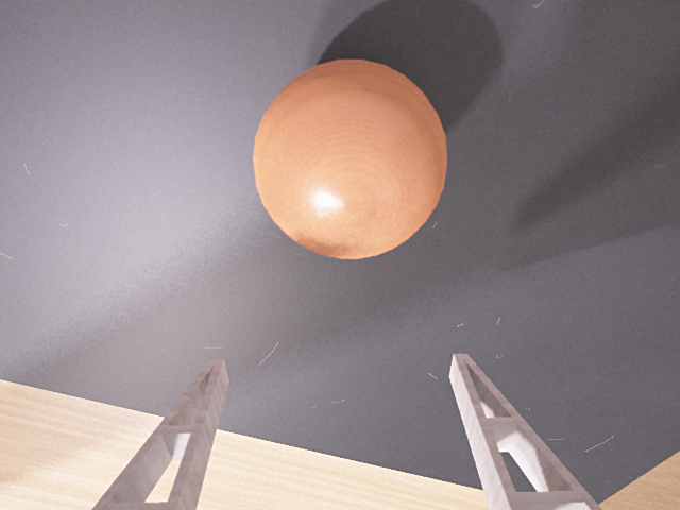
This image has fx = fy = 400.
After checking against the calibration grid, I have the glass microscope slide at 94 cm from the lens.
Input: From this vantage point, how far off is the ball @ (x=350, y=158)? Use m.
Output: 0.071 meters
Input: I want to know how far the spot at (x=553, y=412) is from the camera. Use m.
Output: 0.174 meters
